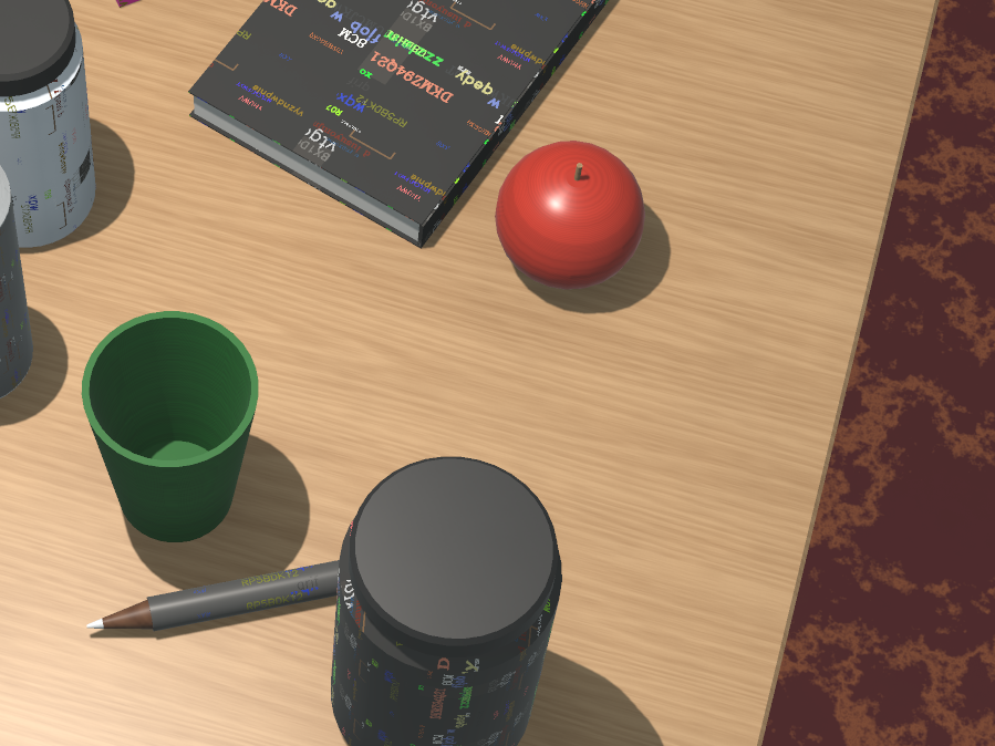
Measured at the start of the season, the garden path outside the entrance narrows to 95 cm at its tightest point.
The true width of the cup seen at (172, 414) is 7 cm.
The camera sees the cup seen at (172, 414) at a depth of 117 cm.
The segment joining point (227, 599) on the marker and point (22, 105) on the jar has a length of 22 cm.
